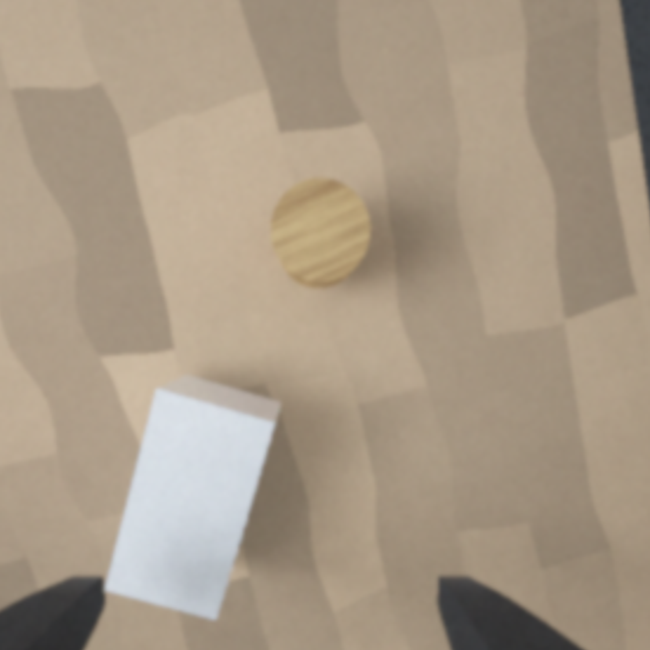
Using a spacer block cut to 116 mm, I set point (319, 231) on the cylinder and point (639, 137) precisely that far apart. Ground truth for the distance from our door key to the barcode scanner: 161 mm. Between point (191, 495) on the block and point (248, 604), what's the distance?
67 mm
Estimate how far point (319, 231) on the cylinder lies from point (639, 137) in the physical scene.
116 mm
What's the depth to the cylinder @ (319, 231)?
154 mm
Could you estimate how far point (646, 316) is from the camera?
195 mm
